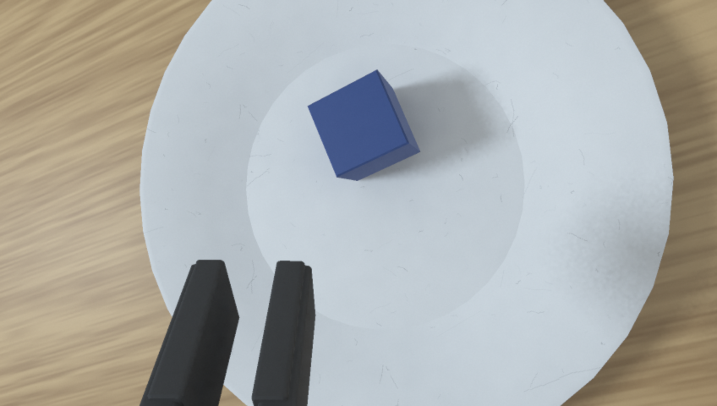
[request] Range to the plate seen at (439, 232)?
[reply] 0.212m.
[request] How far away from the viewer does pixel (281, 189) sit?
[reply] 0.234m.
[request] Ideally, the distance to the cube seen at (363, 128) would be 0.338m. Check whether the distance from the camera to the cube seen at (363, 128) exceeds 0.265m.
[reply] No.
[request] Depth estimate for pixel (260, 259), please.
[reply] 0.237m.
